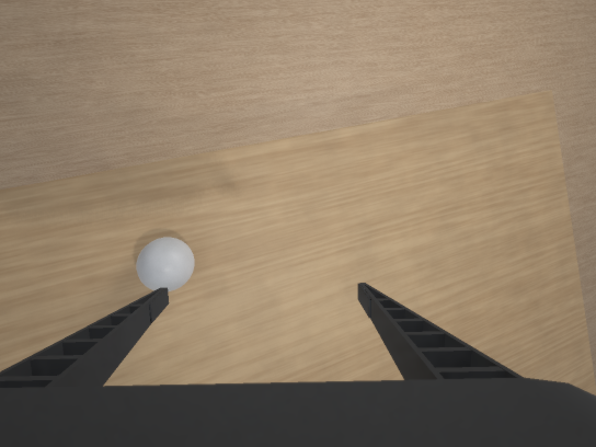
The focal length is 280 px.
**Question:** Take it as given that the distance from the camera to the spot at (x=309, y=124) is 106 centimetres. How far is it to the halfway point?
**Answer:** 53 centimetres

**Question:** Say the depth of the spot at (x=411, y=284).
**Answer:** about 43.4 centimetres

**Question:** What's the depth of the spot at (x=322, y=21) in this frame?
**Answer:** about 105.1 centimetres

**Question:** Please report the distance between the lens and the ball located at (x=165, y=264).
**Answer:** about 26.6 centimetres

